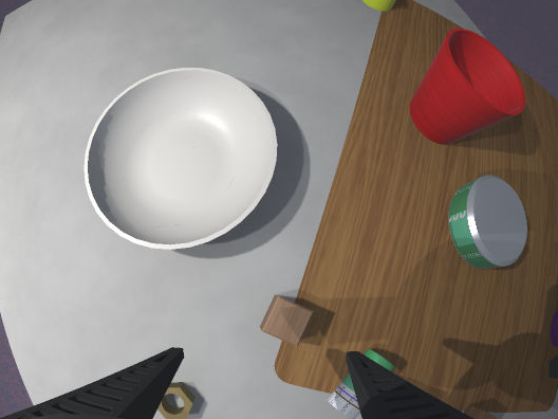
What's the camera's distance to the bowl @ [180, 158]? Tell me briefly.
230 millimetres, roughly.

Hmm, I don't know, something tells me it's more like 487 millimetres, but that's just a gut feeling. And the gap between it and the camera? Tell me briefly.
It's about 230 millimetres away.

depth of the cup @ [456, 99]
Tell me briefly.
I'd estimate 202 millimetres.

